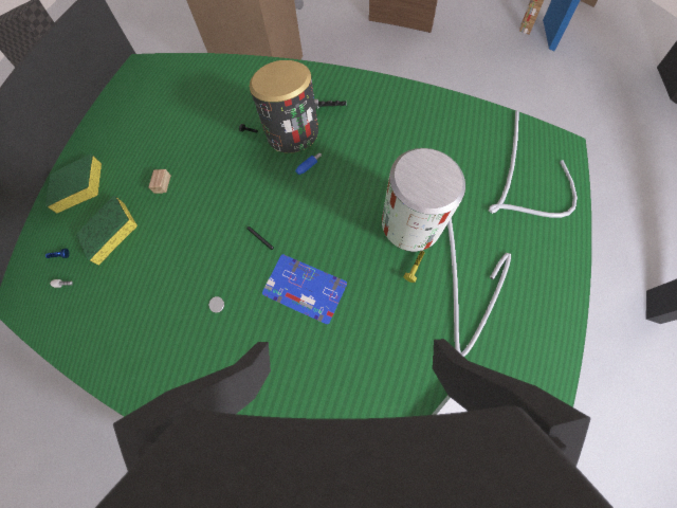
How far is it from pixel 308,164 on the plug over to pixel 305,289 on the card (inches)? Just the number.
6.4

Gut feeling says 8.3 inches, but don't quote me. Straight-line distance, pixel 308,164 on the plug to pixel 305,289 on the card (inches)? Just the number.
6.4

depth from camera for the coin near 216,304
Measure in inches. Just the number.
15.3

